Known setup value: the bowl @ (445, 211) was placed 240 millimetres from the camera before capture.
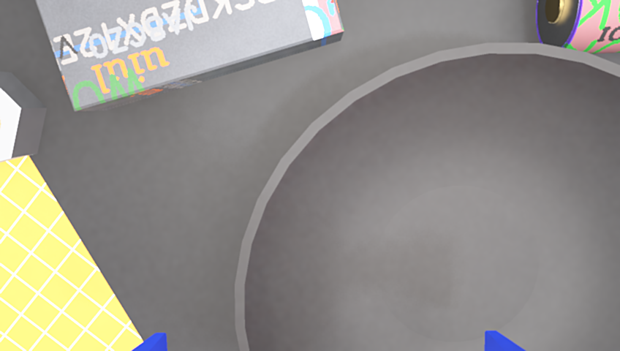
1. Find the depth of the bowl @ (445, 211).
The answer is 240 millimetres.
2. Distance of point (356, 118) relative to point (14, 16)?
It comes to 172 millimetres.
